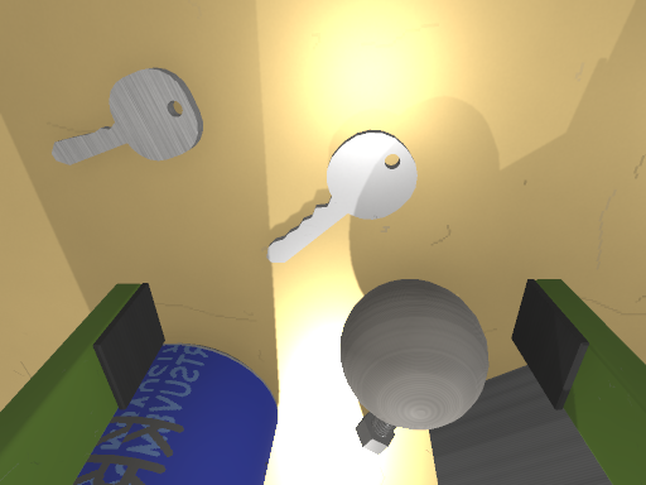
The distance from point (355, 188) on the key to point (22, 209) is 10.6 centimetres.
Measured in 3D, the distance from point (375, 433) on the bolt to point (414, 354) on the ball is 7.1 centimetres.
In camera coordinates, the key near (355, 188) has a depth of 10 centimetres.
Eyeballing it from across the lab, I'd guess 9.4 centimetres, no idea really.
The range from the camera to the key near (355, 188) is 10 centimetres.
